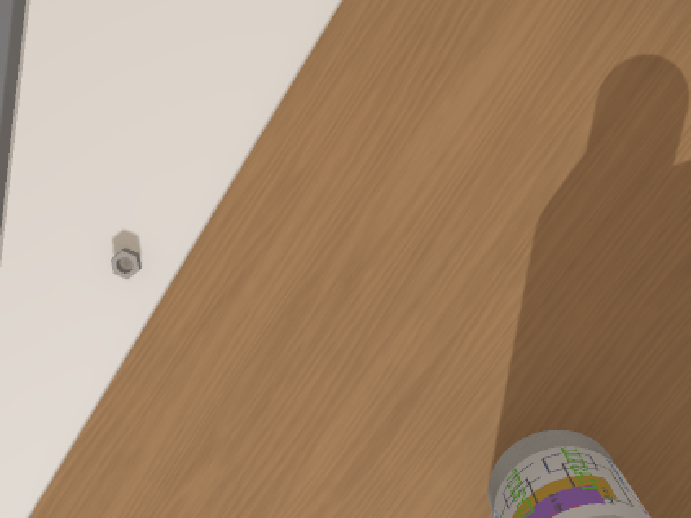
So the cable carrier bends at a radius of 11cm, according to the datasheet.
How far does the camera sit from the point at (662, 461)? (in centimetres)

35.5cm

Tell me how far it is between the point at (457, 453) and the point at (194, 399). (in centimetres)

10.8cm

